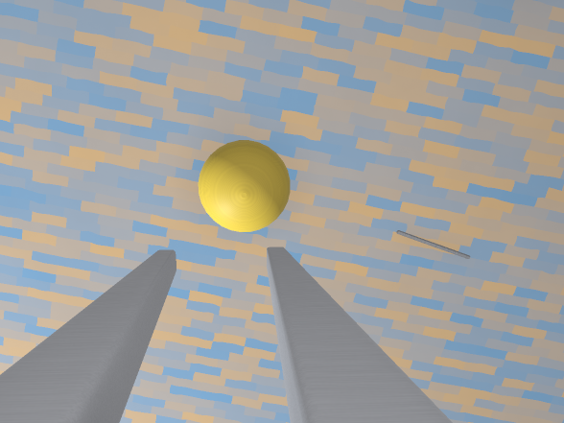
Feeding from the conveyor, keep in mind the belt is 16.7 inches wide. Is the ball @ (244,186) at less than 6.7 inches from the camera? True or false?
False.
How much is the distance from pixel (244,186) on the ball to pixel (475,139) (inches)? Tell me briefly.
~7.7 inches
